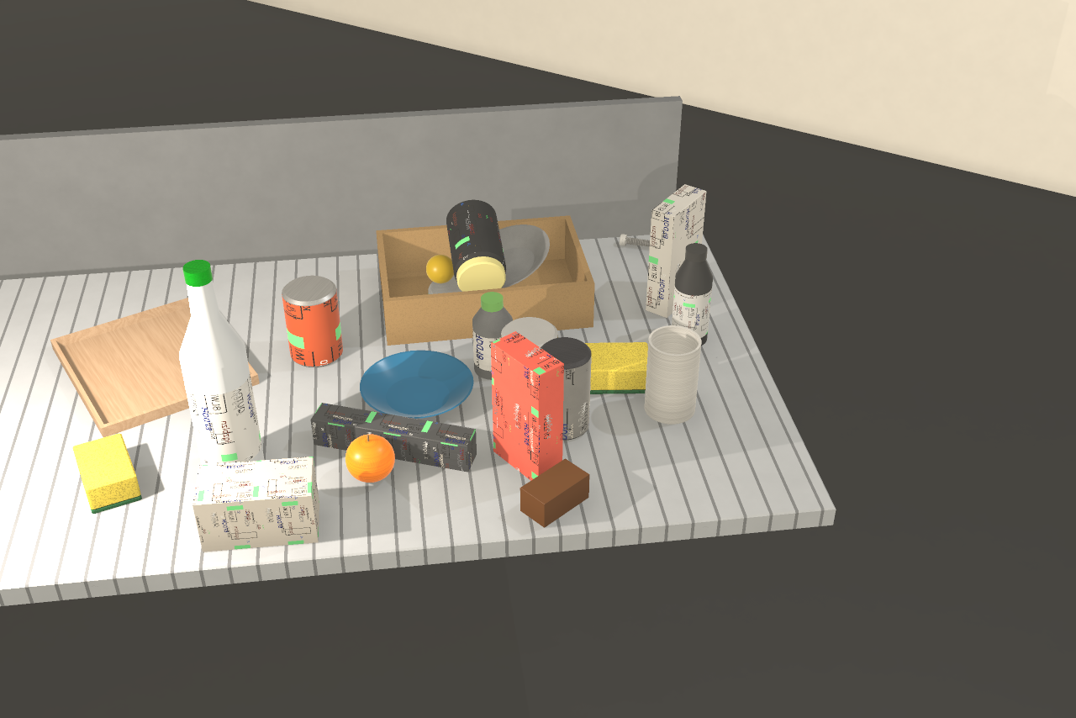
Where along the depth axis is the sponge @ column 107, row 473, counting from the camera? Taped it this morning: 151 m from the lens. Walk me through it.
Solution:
151 m can't be right, so I'll go by the picture.
True size ≈ 5.9 cm
Endpoints: (82, 480), (132, 465)
Size in pixels = √((132 − 82)² + (480 − 465)²) = 52 px
Focal length ≈ 1250 px
Depth = focal length × true size / size in pixels = 1250 × 5.9 / 52 = 141.8 cm
